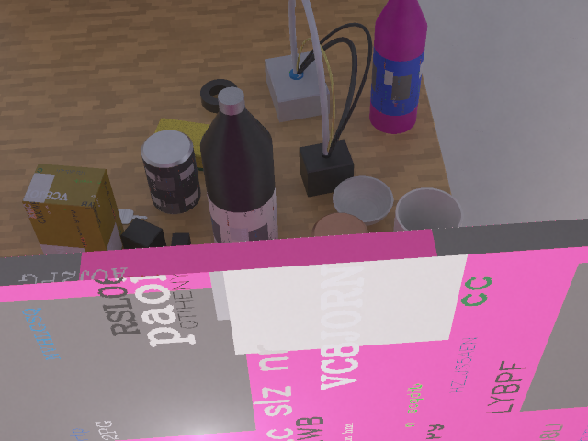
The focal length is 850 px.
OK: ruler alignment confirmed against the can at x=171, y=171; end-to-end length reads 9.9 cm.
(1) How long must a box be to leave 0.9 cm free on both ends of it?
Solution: That would be 11.7 cm.
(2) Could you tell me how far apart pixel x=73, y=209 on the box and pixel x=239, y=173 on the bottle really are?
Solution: 18.2 cm
